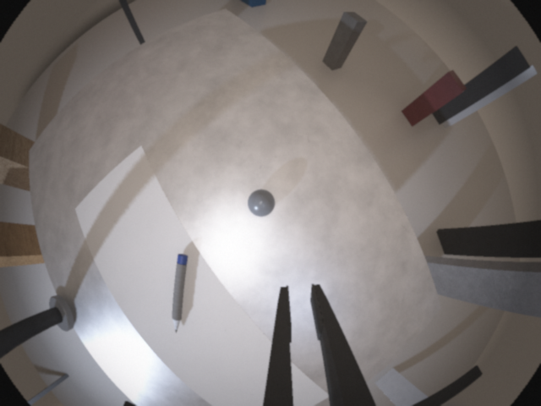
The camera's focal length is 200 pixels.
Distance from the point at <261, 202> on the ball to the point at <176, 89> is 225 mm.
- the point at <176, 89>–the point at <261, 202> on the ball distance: 225 mm
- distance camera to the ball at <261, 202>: 200 mm
